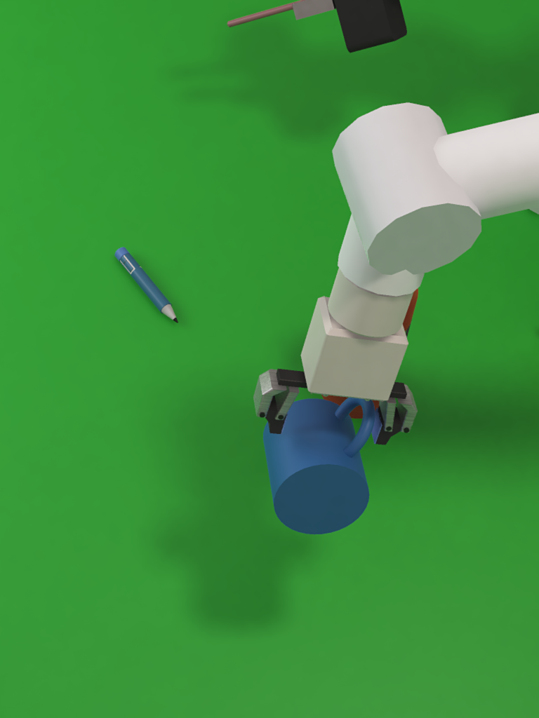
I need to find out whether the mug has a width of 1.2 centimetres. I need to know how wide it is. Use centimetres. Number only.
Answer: 7.8
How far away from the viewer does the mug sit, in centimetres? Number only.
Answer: 109.5
